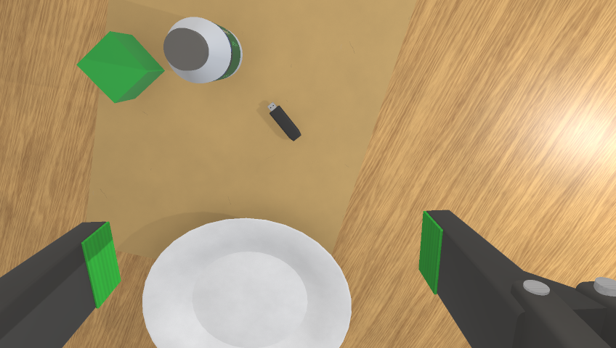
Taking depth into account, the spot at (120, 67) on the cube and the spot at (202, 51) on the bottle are 11.7 centimetres apart.
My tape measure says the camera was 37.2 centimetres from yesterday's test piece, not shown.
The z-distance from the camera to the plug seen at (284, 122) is 38.6 centimetres.
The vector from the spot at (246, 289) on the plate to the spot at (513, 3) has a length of 44.5 centimetres.
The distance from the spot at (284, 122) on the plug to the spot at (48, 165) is 27.4 centimetres.
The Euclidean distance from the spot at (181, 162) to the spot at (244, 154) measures 7.3 centimetres.
